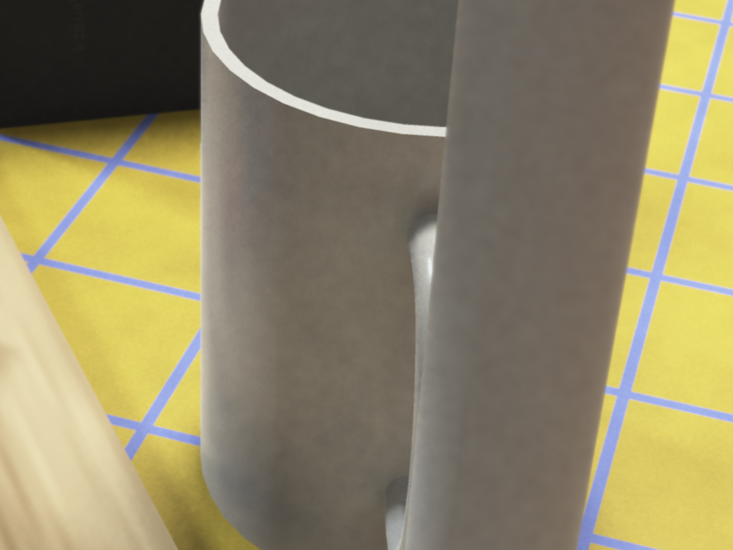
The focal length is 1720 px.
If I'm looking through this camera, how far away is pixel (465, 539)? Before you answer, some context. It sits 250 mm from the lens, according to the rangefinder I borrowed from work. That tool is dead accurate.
Using the given value, 250 mm.
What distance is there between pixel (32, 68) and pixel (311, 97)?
It comes to 180 mm.
